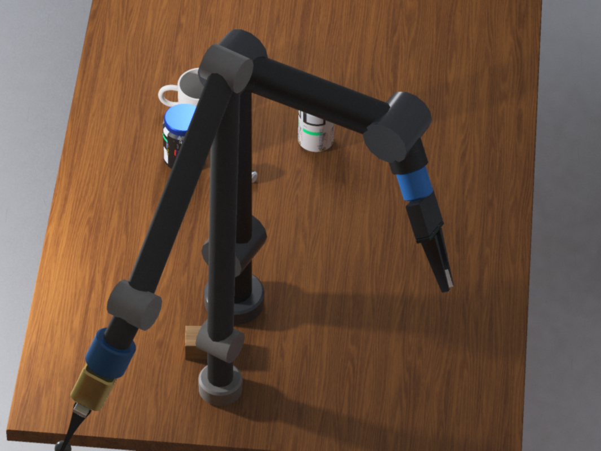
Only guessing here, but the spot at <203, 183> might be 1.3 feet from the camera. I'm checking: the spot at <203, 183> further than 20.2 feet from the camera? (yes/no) no
